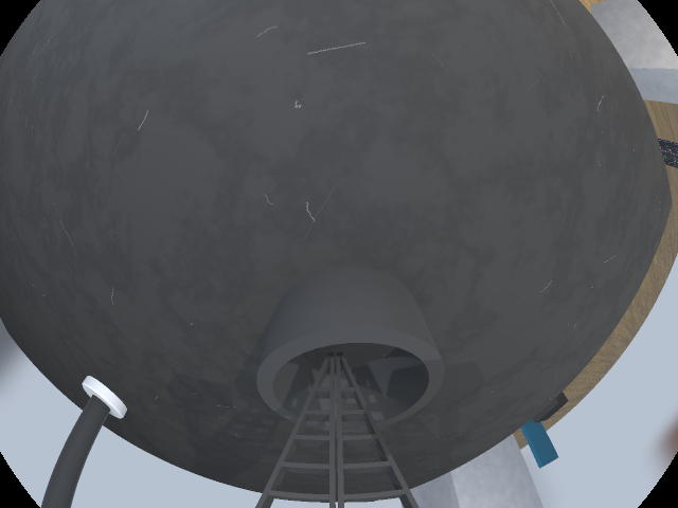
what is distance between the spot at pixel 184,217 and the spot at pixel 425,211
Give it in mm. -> 128 mm
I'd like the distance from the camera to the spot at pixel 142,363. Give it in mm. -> 171 mm
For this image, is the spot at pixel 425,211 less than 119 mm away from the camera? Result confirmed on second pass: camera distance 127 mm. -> no
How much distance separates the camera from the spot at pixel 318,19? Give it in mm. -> 82 mm
